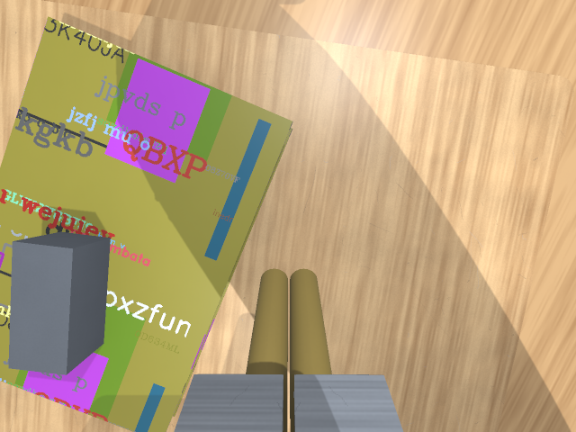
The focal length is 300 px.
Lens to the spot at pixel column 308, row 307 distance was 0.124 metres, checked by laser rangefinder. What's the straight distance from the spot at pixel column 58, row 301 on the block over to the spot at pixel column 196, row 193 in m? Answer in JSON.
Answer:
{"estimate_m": 0.102}
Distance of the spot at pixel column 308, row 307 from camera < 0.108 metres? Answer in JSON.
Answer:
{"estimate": false}
